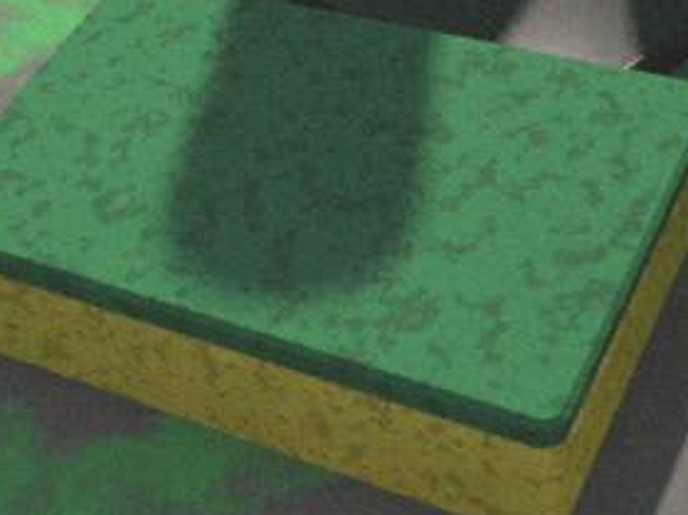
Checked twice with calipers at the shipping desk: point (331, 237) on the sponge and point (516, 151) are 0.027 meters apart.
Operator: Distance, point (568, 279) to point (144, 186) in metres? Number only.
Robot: 0.057
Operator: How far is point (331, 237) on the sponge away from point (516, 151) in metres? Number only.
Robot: 0.027
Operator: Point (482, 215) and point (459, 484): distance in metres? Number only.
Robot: 0.033
